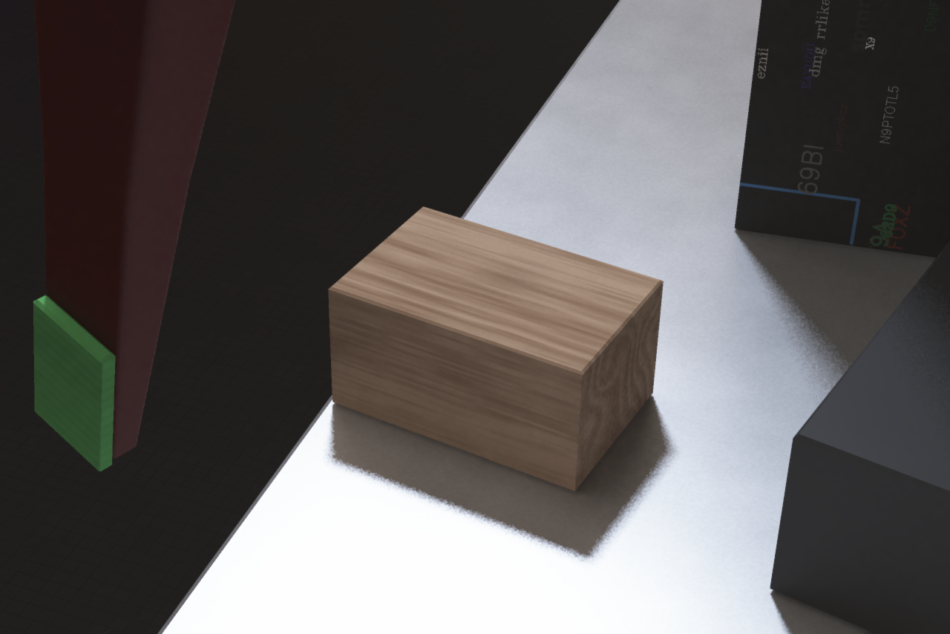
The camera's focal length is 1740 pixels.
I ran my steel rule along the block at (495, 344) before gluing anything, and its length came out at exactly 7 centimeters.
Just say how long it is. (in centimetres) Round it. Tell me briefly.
The span of the block at (495, 344) along its longest direction is 7 centimeters.
